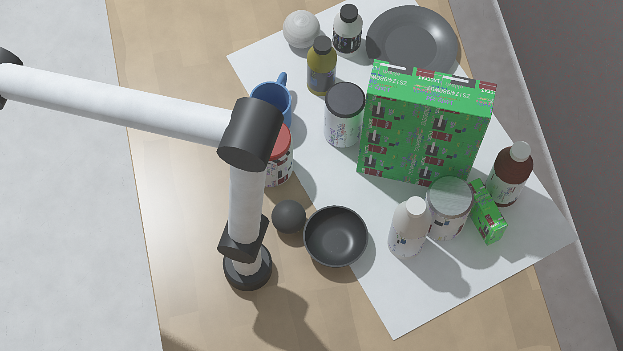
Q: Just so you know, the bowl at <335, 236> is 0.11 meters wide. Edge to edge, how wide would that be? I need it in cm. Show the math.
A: Physical span = 11.0 cm (your figure)
So the width is 11.0 cm.
